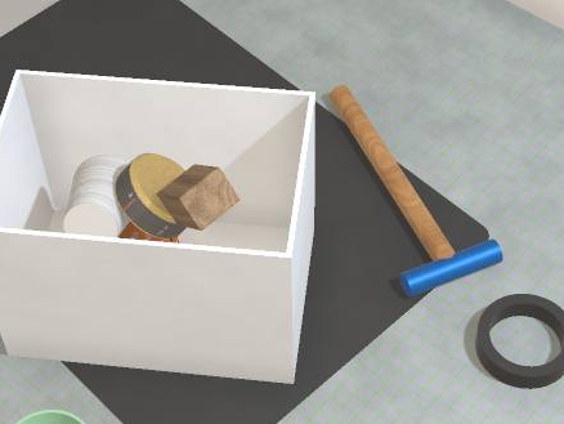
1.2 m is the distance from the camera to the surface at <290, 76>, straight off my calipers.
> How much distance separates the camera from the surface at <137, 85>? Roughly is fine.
1 m
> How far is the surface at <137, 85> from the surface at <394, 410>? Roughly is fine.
0.3 m
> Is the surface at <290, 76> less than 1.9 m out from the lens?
Yes
